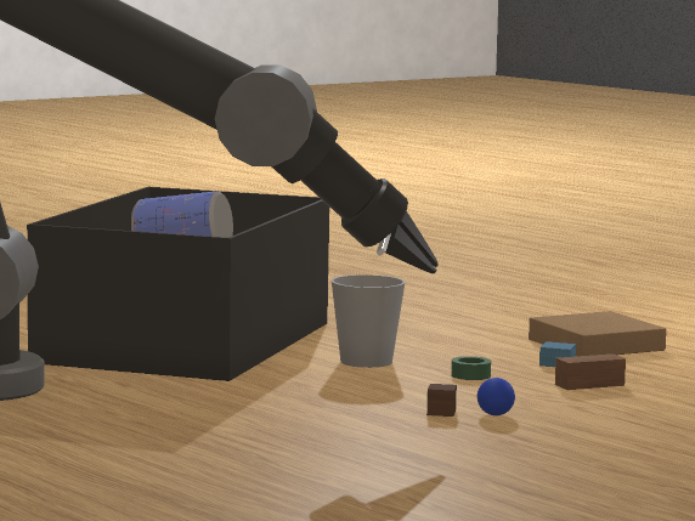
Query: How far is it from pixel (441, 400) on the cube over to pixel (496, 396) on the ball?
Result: Around 0.2 feet.
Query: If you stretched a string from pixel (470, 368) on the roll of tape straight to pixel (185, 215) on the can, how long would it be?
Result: Around 1.3 feet.
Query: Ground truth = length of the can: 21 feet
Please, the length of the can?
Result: Roughly 0.4 feet. The 21 feet figure must have the wrong number or unit.
